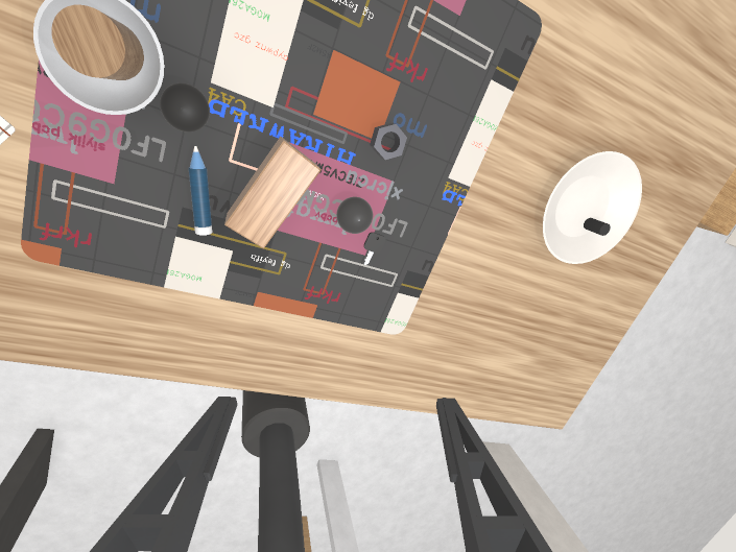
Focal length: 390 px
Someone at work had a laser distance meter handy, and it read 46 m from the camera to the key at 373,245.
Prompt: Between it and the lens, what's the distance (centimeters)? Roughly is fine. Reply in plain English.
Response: That 46 m doesn't fit this picture. I'd estimate 46 centimetres.

